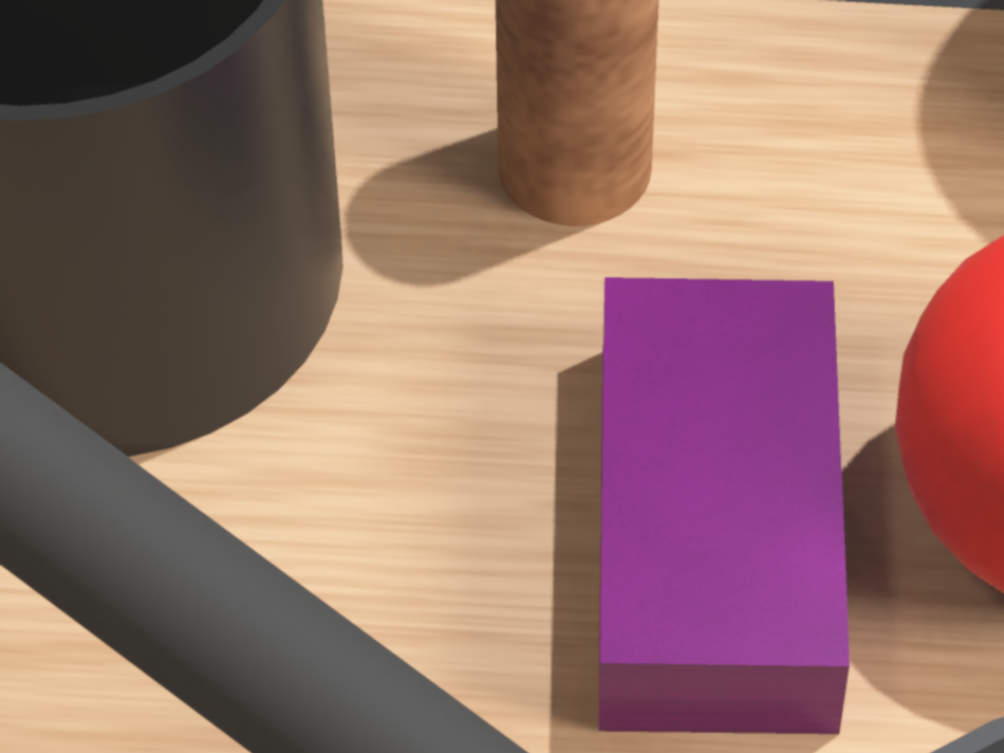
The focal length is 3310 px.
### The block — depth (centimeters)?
57

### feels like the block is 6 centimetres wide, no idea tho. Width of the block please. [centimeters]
4

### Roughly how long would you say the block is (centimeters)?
8

